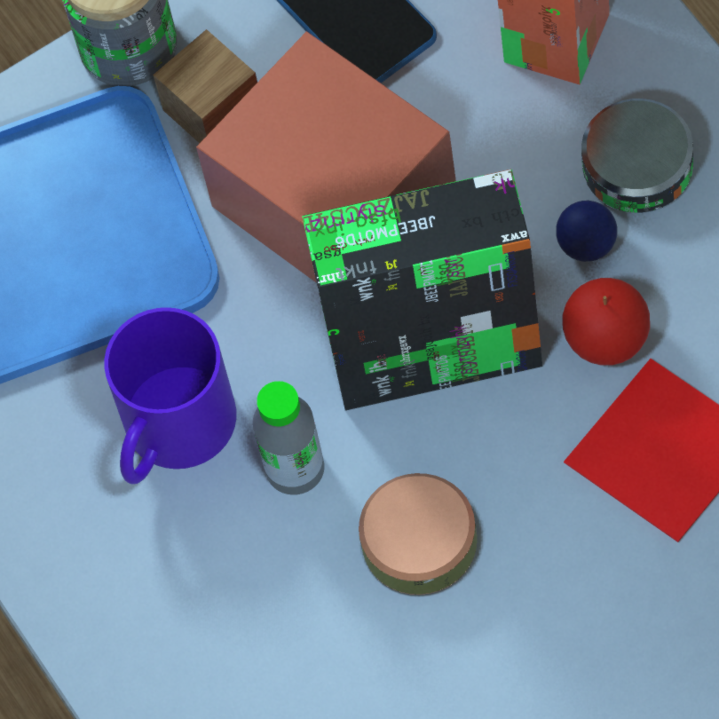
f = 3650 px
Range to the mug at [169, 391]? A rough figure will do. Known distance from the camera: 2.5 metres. 2.5 metres
